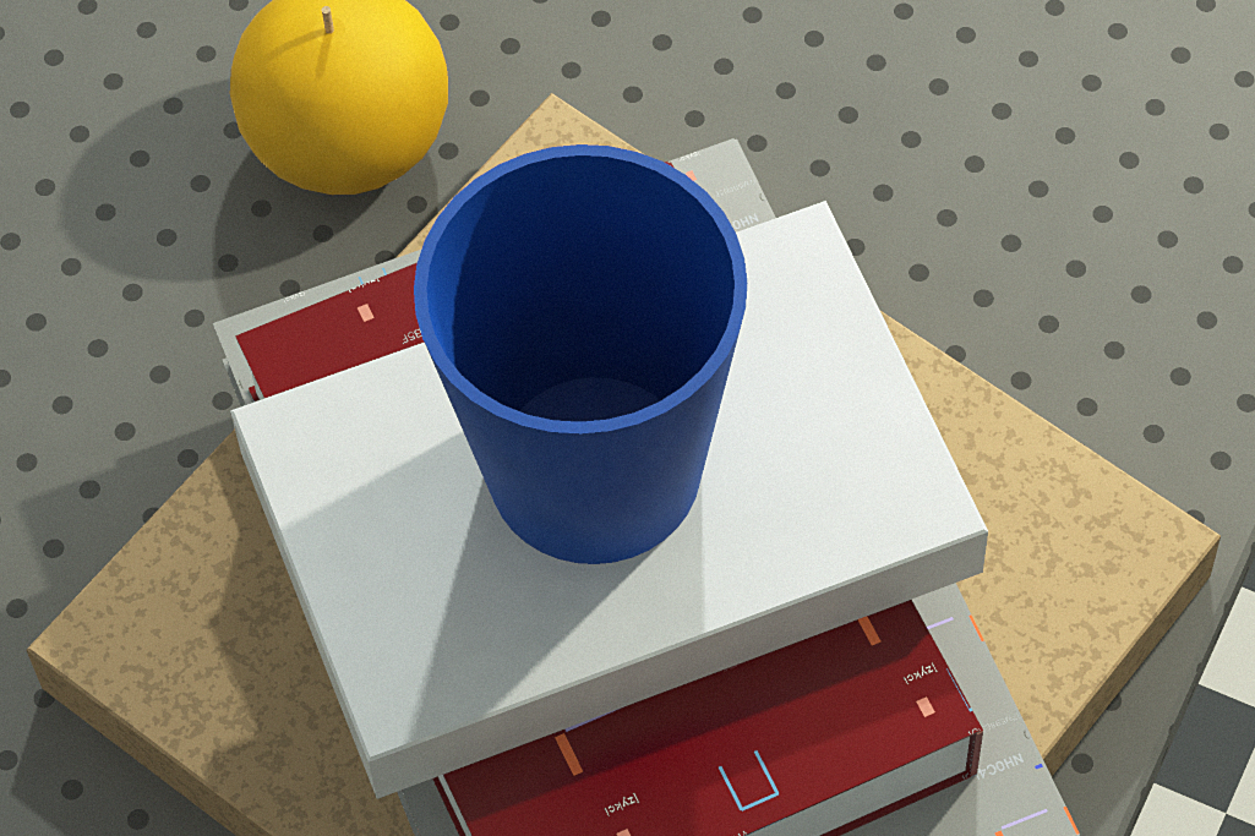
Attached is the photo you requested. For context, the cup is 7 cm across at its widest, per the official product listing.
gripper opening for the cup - 7 cm
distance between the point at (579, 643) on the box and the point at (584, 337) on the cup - 7 cm
